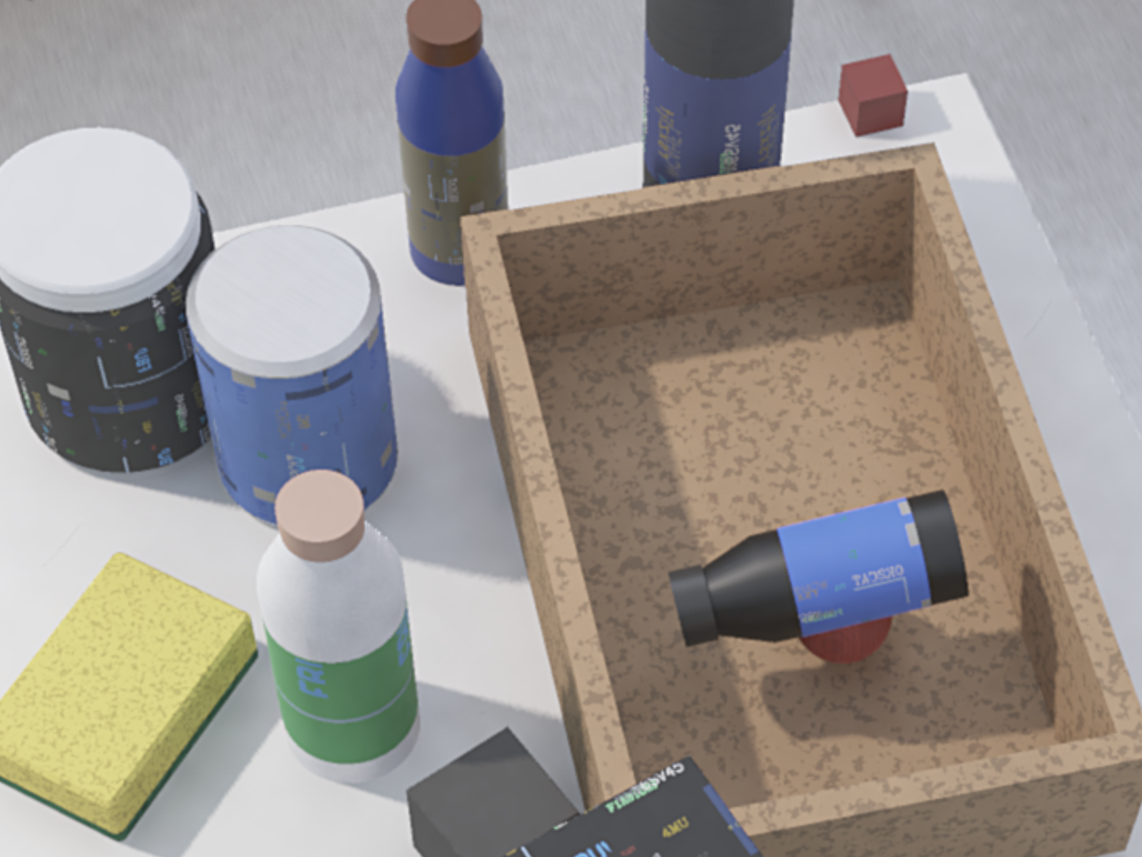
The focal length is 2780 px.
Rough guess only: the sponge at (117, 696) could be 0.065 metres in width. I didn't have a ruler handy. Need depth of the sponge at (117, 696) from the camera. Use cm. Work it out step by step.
True span: about 6.9 cm
Endpoints: (45, 641), (190, 747)
Apparent span = sqrt((190 - 45)^2 + (747 - 641)^2) = 180 px
Depth = focal length * true span / apparent span = 2780 * 6.9 / 180 = 106.6 cm
